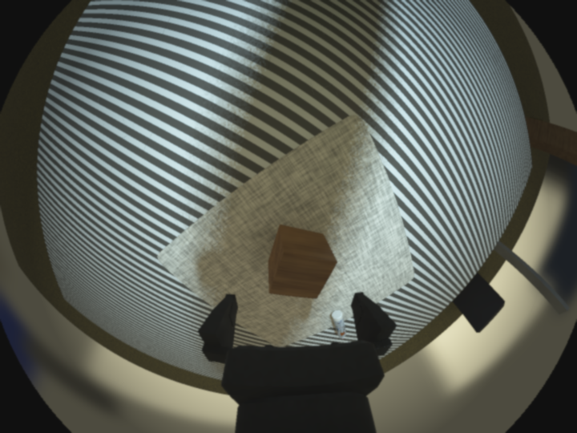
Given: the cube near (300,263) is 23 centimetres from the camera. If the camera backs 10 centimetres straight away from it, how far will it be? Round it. 33 centimetres
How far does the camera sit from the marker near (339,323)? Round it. around 39 centimetres
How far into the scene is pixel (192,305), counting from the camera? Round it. around 35 centimetres
